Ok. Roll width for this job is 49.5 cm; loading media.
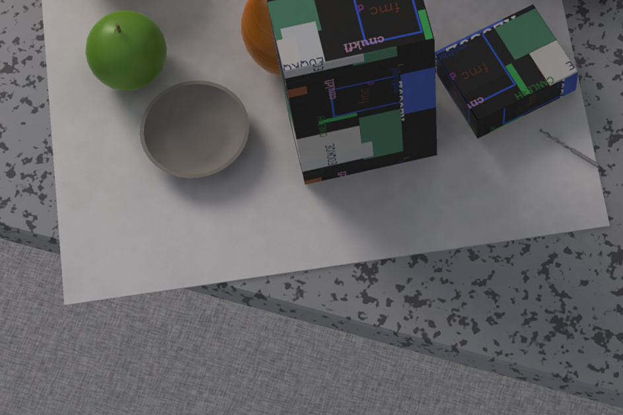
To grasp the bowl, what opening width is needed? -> Maybe 8.1 cm.
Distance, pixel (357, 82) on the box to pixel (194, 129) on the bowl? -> Approximately 18.8 cm.
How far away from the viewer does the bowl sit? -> That's 130.8 cm.
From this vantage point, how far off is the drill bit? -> I'd say 129.7 cm.
